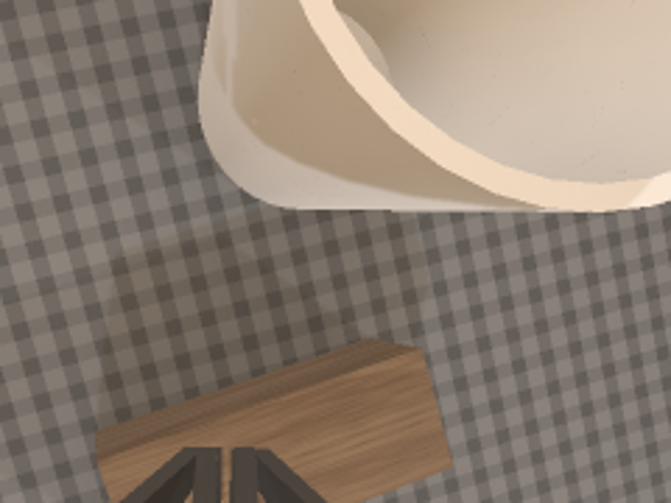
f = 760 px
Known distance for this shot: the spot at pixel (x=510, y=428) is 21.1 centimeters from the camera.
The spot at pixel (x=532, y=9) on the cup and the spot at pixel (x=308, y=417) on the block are 8.9 centimeters apart.
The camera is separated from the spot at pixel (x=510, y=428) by 21.1 centimeters.
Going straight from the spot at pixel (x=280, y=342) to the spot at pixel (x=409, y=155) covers 11.4 centimeters.
